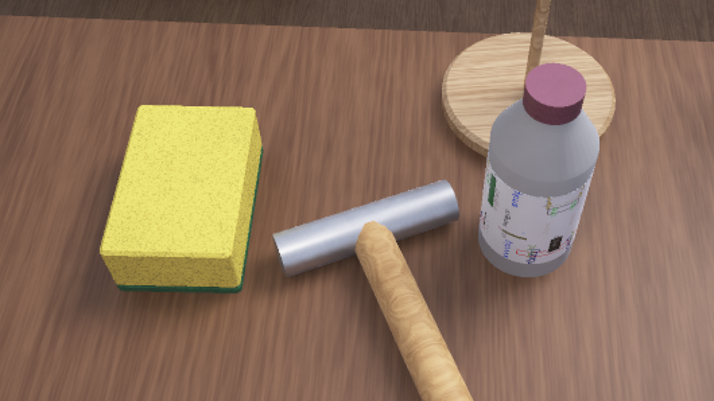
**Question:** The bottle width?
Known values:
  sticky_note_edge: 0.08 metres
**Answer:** 0.05 metres wide.

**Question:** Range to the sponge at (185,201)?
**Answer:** Depth: 0.5 metres.

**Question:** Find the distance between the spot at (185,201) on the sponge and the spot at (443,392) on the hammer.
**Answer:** Around 0.18 metres.

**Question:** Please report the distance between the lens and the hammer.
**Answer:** It's about 0.45 metres away.

